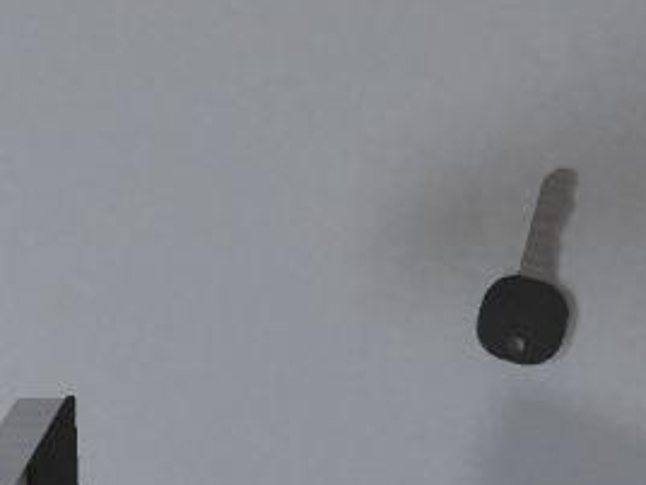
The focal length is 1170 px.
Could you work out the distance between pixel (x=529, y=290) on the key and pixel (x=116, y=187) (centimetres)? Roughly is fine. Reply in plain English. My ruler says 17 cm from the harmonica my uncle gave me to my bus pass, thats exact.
Somewhere around 9 cm.
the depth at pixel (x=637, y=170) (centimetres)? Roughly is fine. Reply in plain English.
Roughly 26 cm from the viewpoint.
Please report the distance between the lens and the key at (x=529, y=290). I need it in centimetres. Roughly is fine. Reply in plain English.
Close to 25 cm.
